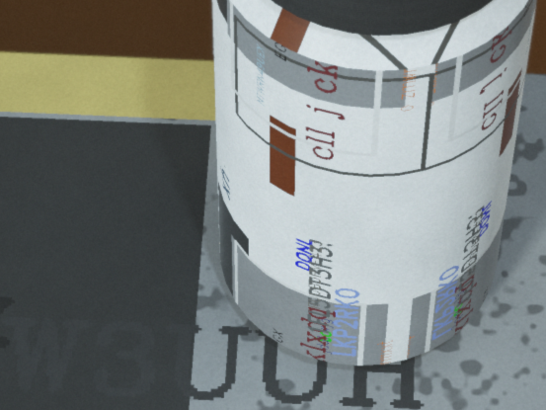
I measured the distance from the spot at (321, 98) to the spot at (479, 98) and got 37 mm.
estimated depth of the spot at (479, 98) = 526 mm
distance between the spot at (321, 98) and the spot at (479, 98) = 37 mm
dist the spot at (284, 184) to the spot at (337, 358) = 71 mm
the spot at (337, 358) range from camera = 604 mm
